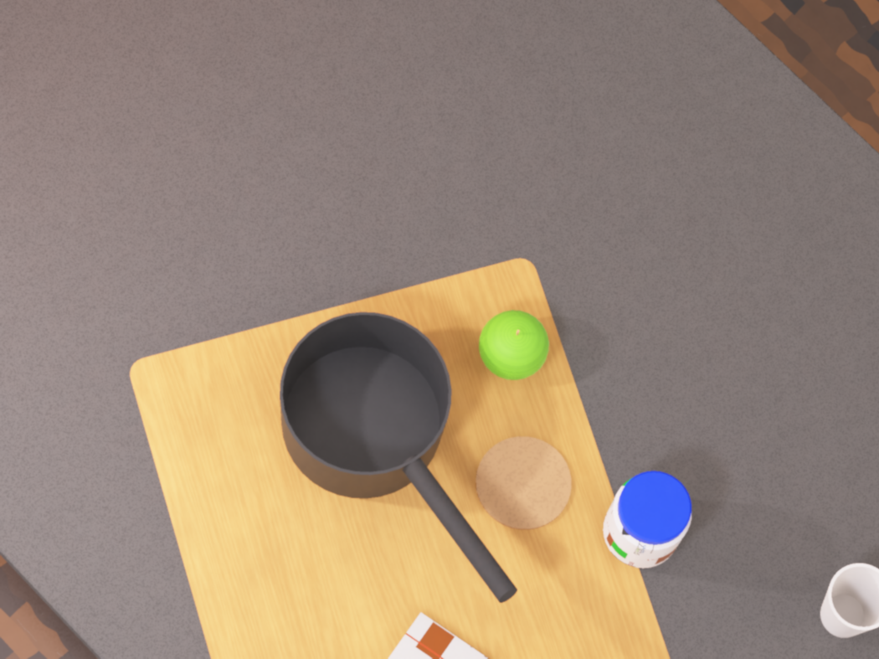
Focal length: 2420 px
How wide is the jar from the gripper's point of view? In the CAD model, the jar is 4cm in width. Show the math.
Real size ≈ 4.0 cm (as stated)
So the width is 4.0 cm.
